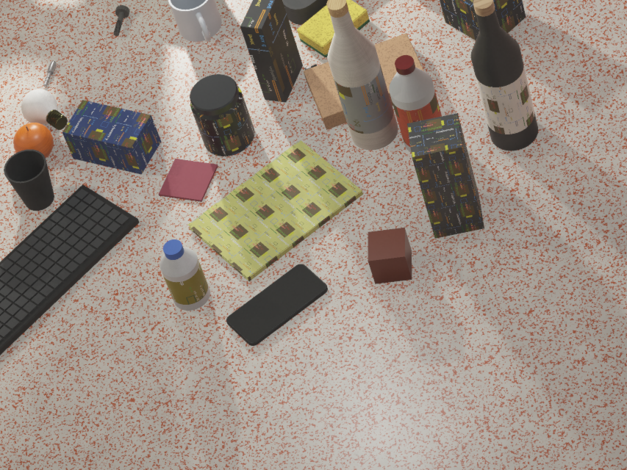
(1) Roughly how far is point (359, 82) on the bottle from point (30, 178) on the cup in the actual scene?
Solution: 0.58 meters.
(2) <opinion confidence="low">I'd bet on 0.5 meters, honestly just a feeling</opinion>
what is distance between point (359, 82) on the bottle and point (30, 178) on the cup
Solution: 0.58 meters.
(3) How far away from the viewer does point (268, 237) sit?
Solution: 4.35 meters.
